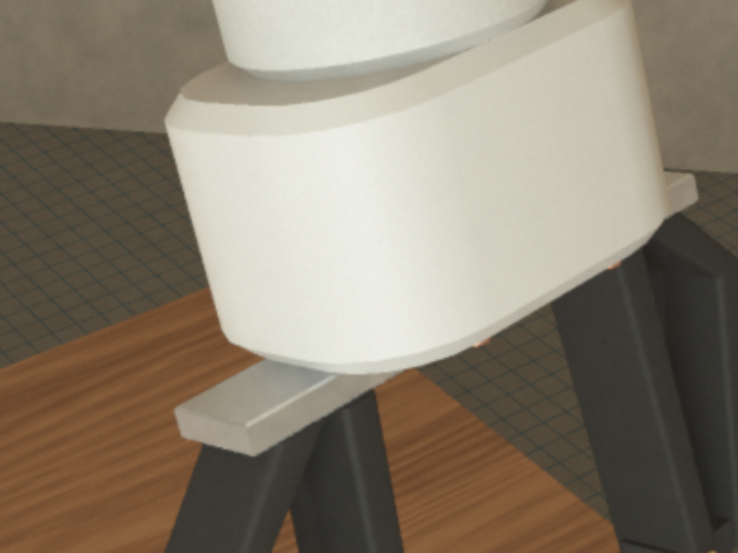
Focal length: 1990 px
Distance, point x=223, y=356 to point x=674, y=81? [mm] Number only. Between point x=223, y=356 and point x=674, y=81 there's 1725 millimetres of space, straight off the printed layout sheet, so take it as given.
1725
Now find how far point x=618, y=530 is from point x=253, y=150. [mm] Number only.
138
